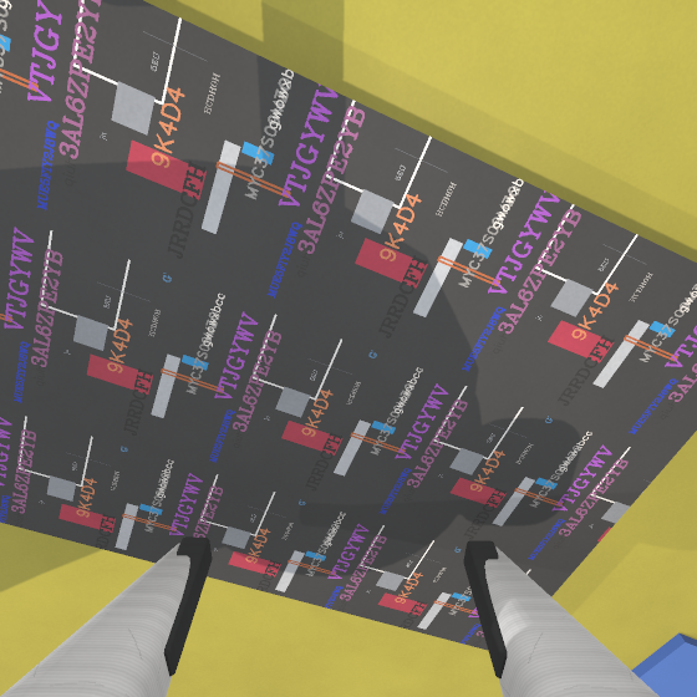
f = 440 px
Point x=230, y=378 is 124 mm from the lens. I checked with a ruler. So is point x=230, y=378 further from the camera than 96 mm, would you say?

Yes

